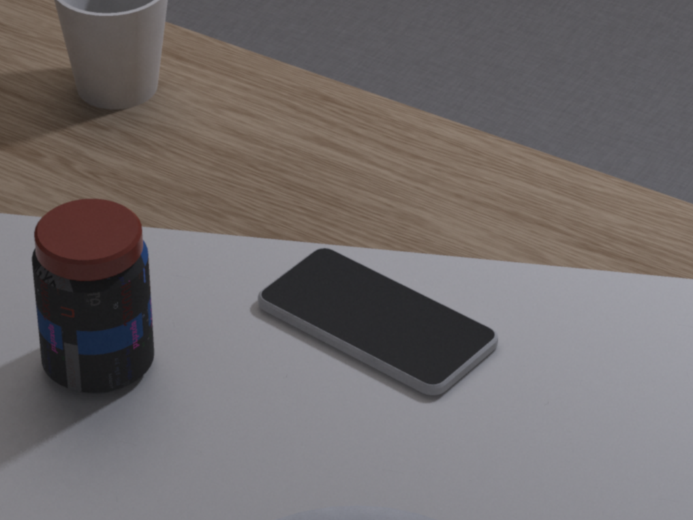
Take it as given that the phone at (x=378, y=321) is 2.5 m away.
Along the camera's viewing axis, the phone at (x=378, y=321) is 2.5 m out.
